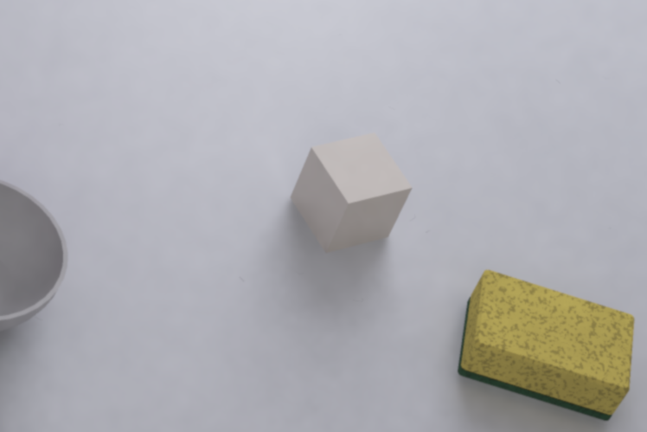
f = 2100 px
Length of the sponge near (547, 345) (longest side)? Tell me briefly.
About 0.4 feet, I think.
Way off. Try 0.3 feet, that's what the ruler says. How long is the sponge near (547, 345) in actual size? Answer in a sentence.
I'll go with the given 0.3 feet.
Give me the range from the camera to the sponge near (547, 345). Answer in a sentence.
It's 3.7 feet away.
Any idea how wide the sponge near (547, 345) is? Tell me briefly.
0.2 feet
